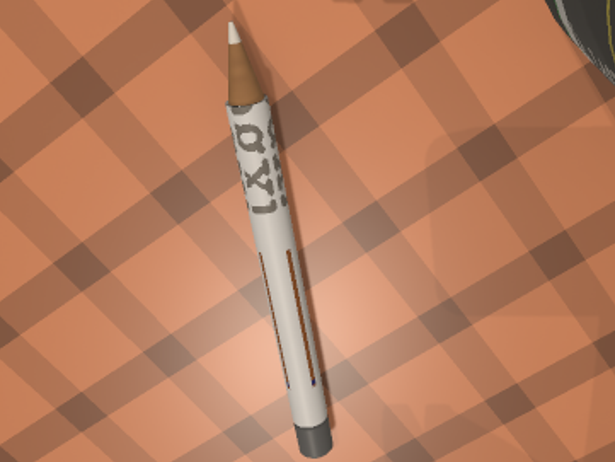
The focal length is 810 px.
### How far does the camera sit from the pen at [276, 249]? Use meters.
0.189 m

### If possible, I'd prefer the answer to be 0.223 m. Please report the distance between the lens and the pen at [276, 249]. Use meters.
0.189 m

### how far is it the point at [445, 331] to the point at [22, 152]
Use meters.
0.111 m

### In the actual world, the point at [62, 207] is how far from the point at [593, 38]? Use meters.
0.129 m

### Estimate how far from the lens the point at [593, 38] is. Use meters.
0.127 m

